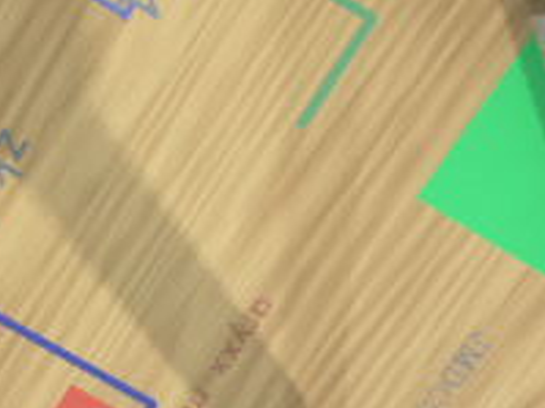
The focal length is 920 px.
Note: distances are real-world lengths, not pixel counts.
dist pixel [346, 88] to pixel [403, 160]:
0.015 meters
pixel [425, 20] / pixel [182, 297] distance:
0.06 meters
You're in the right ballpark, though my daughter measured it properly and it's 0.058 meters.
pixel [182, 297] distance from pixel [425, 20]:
0.058 meters
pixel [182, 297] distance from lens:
0.152 meters
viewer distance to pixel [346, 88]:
0.146 meters
